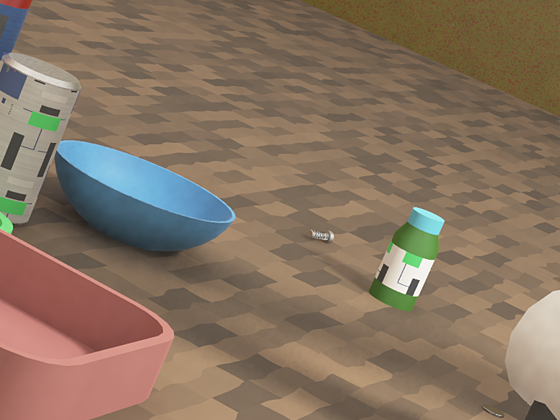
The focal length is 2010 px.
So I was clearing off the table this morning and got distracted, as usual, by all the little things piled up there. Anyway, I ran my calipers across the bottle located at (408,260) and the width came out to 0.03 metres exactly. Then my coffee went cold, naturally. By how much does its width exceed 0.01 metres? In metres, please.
0.02

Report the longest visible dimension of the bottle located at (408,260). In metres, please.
0.07

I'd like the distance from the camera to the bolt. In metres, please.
1.41

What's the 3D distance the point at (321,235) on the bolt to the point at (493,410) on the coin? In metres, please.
0.28

